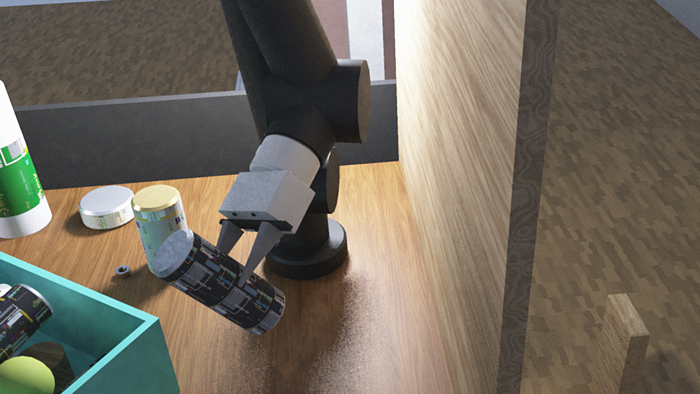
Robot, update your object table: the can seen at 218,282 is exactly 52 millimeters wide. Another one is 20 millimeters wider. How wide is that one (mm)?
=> 72
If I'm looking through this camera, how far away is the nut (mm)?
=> 1035
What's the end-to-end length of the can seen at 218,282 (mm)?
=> 141
